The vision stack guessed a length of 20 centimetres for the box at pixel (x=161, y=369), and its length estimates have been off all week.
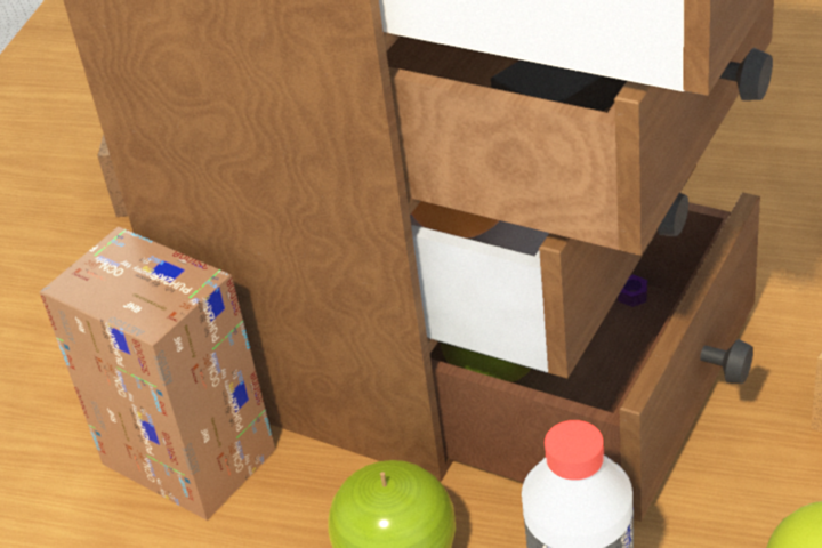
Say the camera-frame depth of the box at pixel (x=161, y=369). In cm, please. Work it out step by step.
Actual size ≈ 18.6 cm
Opposite edges: (115, 229), (218, 509)
Apparent size = sqrt((218 - 115)^2 + (509 - 229)^2) = 298 px
Focal length ≈ 1530 px
Distance from the camera = focal length * actual size / apparent size = 1530 * 18.6 / 298 = 95.5 cm
